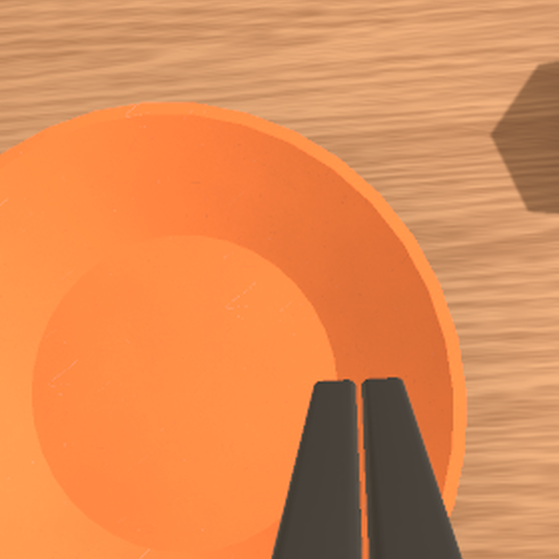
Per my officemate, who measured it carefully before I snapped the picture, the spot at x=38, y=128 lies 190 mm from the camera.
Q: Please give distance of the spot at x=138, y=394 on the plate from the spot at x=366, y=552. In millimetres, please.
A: 59
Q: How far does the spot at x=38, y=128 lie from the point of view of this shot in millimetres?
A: 190
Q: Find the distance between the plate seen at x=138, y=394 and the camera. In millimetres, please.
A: 184
